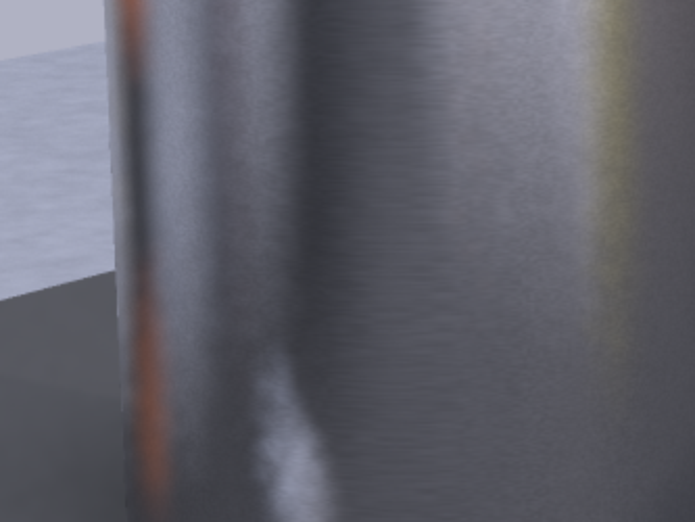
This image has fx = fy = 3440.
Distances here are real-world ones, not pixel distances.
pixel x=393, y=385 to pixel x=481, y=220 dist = 0.022 m.
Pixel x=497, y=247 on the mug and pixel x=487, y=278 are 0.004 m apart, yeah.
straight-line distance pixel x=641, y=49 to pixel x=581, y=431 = 0.047 m.
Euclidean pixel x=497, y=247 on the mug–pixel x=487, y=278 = 0.004 m.
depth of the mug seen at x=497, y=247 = 0.412 m.
